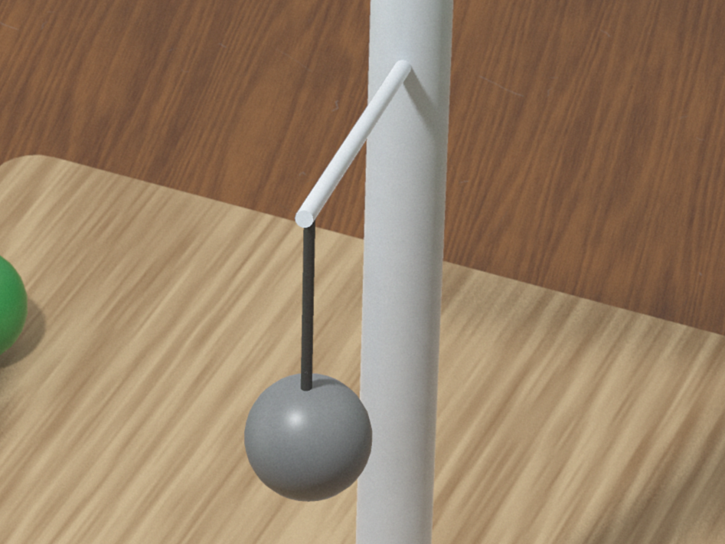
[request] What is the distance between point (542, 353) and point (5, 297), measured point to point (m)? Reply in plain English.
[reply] Measured point to point, point (542, 353) and point (5, 297) are 0.21 m apart.
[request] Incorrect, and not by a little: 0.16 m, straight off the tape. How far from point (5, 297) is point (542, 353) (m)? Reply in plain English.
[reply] The straight-line distance between point (542, 353) and point (5, 297) is 0.16 m.
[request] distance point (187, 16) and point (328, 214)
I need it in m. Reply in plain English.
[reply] The distance from point (187, 16) to point (328, 214) is 0.12 m.
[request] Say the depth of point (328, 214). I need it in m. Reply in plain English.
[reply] In camera coordinates, point (328, 214) has a depth of 1.43 m.
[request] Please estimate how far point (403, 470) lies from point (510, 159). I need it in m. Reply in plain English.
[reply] As the crow flies, point (403, 470) to point (510, 159) is 0.29 m.
